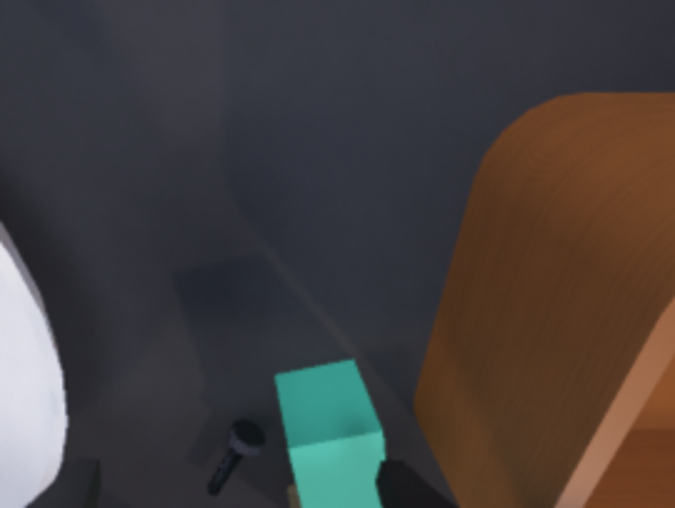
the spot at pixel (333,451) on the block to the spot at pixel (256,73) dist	0.11 metres.
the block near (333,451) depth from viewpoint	0.16 metres.
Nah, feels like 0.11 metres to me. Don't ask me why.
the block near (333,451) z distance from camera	0.16 metres.
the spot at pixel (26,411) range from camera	0.13 metres.
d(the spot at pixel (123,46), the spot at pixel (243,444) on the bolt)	0.14 metres.
